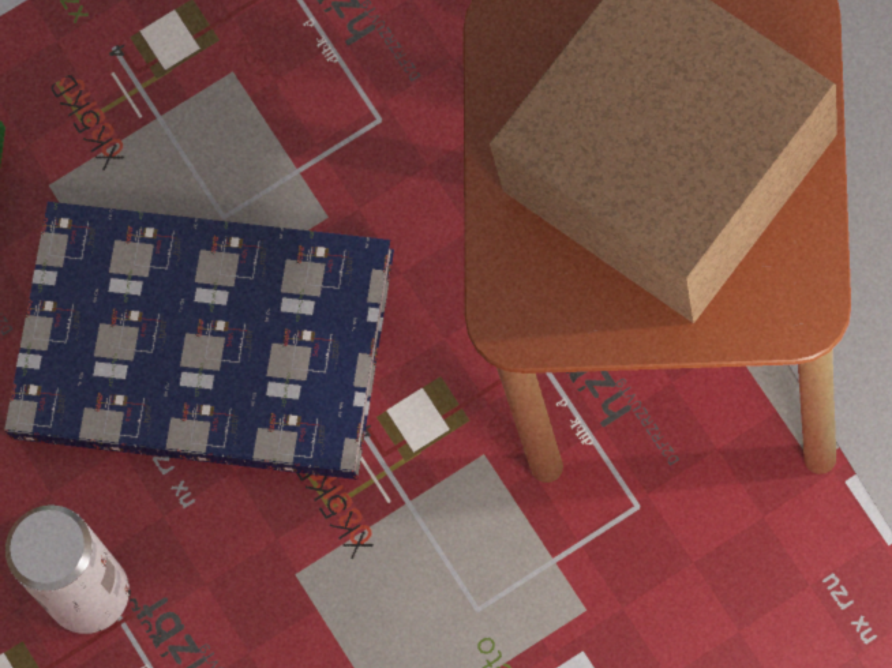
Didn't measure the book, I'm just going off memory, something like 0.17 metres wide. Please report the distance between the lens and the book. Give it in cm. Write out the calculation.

True size ≈ 15.9 cm
Edges: (185, 458), (213, 219)
Apparent size = √((213 − 185)² + (458 − 219)²) = 241 px
Focal length ≈ 3980 px
Distance from the camera = focal length × true size / apparent size = 3980 × 15.9 / 241 = 262.6 cm
